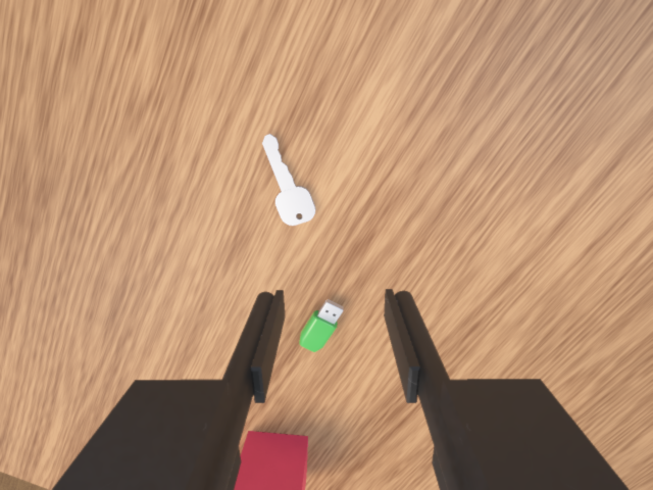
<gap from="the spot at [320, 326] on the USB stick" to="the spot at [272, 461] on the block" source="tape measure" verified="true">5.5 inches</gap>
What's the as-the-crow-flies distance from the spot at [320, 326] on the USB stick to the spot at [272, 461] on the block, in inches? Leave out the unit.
5.5
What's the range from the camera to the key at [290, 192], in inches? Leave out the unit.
8.9
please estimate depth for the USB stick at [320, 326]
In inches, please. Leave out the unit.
10.1
